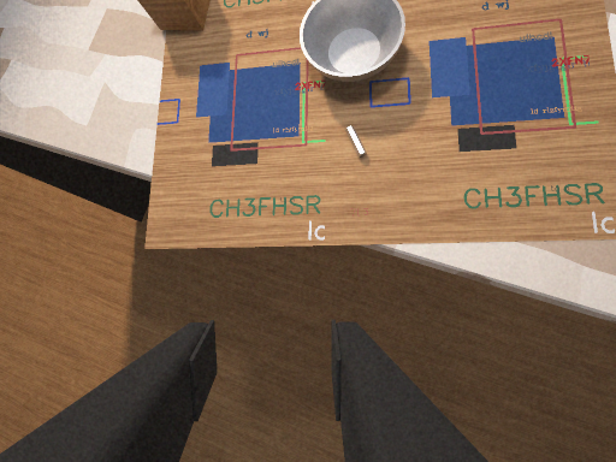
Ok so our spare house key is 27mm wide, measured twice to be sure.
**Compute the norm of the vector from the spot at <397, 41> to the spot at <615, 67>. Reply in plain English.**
Measured in 3D, the distance from the spot at <397, 41> to the spot at <615, 67> is 185mm.

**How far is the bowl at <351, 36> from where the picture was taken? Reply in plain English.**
The distance from the camera to the bowl at <351, 36> is 405mm.

